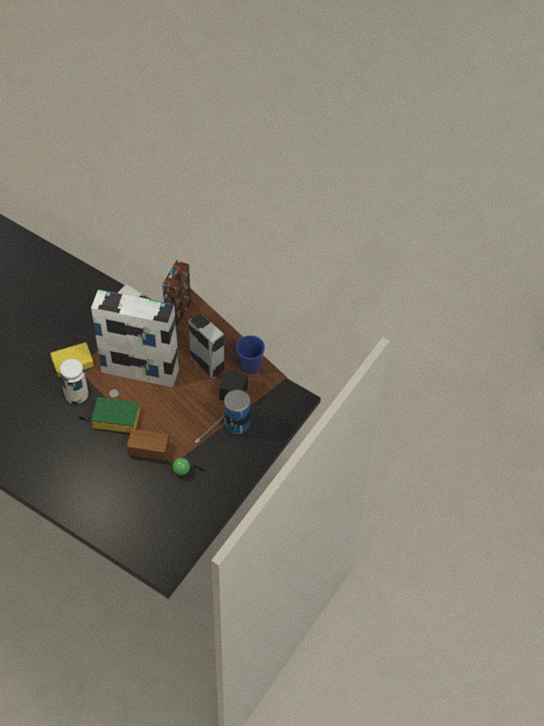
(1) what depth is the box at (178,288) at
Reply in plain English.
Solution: Close to 11.7 ft.
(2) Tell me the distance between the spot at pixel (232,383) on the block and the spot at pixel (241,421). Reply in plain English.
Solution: Around 0.4 ft, point to point.
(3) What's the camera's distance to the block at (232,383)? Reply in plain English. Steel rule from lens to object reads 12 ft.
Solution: 12 ft from the camera.
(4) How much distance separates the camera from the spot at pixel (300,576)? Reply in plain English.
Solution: It's 12.5 ft away.
